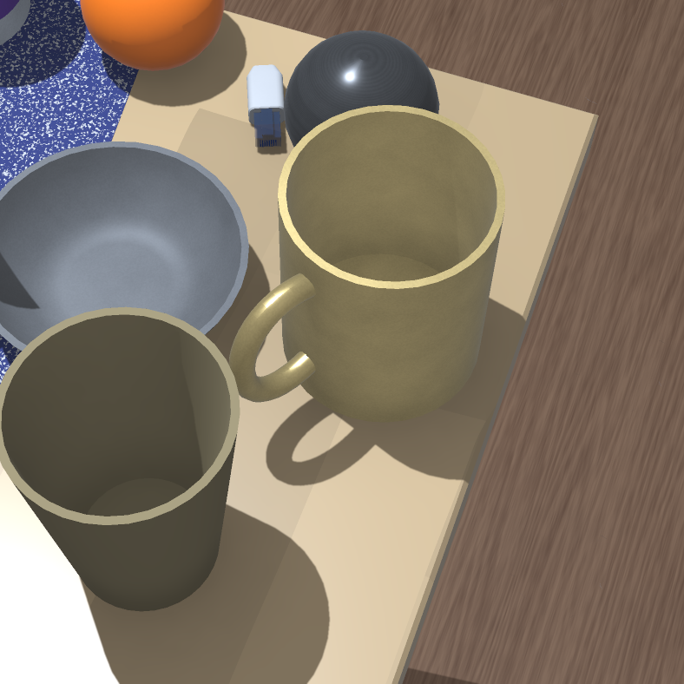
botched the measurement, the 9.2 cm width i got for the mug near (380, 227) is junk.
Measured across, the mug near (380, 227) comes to 7.9 cm.
